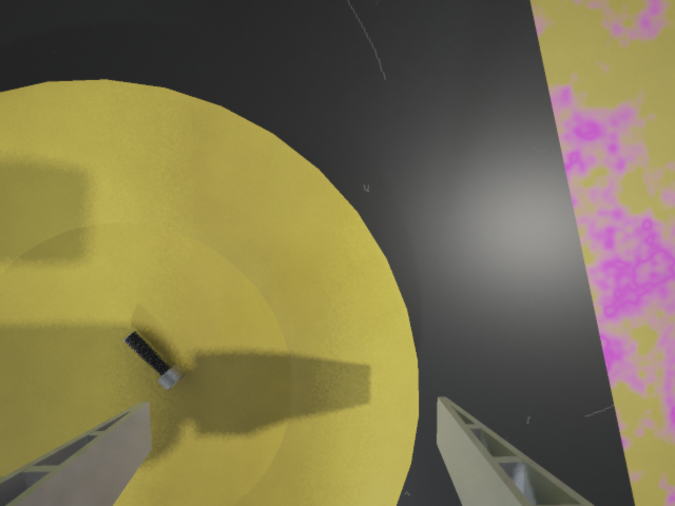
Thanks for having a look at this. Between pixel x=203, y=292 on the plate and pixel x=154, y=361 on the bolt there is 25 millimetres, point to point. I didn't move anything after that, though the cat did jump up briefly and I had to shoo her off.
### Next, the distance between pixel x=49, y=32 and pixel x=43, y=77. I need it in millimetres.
around 14 millimetres

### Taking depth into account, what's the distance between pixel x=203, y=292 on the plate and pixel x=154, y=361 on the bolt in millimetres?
25 millimetres

